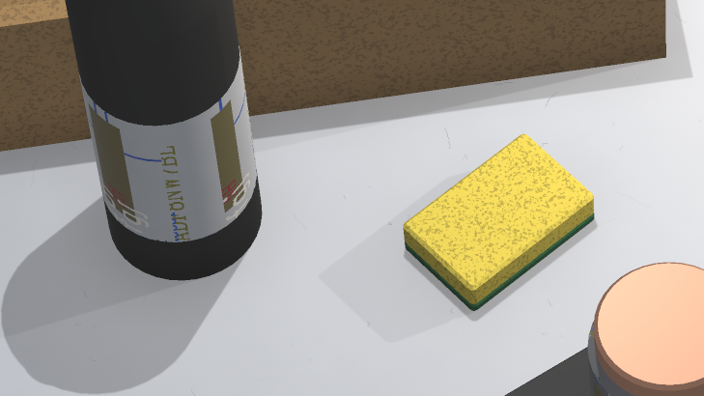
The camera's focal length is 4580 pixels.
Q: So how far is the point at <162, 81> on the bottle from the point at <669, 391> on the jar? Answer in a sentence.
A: They're about 0.43 metres apart.
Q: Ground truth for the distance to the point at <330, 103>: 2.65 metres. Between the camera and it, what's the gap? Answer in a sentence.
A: I'll go with the given 2.65 metres.
